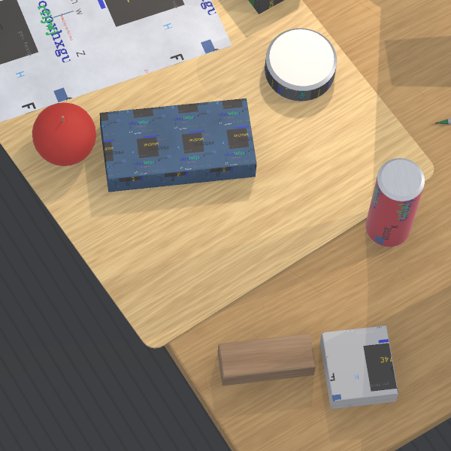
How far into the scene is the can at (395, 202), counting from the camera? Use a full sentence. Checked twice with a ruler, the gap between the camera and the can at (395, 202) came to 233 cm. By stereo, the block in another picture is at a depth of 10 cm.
Relative to the camera, the can at (395, 202) sits at a depth of 233 cm.
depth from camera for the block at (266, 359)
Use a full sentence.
Seen from the camera, the block at (266, 359) lies at a depth of 235 cm.
